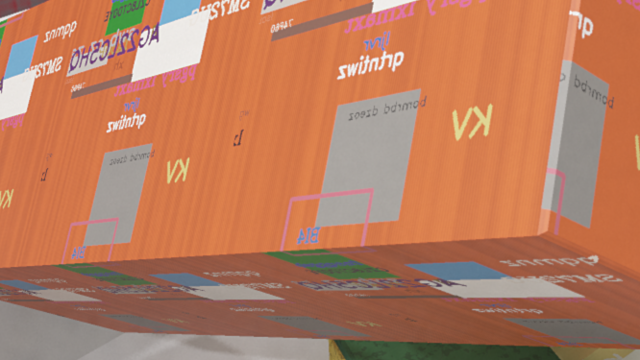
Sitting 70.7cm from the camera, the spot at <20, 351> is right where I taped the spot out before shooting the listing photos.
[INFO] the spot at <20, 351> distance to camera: 70.7cm
